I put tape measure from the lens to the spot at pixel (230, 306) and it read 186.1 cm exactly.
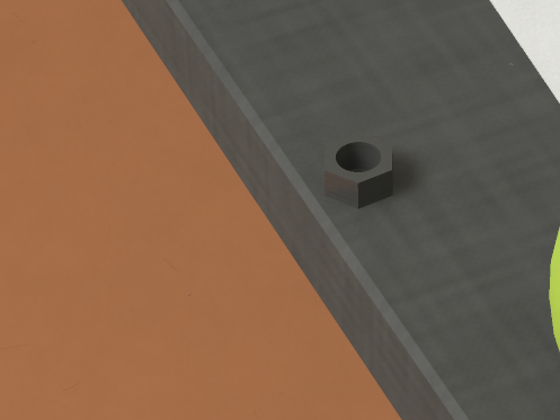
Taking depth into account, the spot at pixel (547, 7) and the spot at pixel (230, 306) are 116.4 cm apart.
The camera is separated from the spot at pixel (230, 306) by 186.1 cm.
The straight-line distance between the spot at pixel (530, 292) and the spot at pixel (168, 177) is 133.5 cm.
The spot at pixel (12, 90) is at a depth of 203.5 cm.
